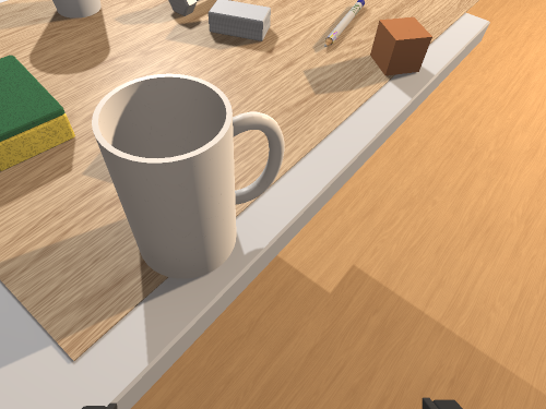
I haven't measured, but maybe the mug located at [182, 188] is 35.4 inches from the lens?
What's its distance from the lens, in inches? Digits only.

7.8

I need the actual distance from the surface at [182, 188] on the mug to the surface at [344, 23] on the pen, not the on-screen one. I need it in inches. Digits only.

14.4

